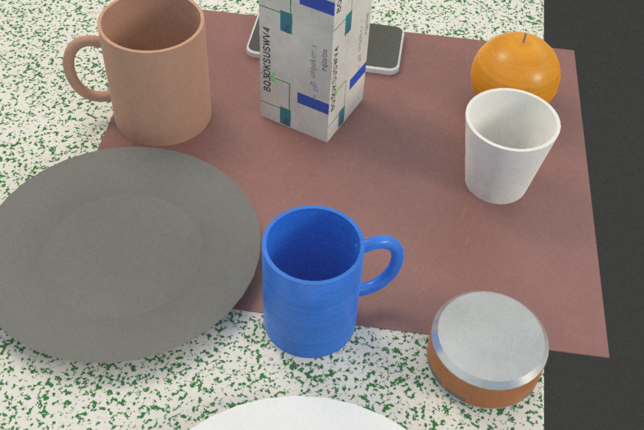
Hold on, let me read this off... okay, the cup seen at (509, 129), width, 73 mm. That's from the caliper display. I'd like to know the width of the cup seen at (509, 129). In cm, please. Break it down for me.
Real span ≈ 7.3 cm, as given
No estimate is needed, so the answer is 7.3 cm.
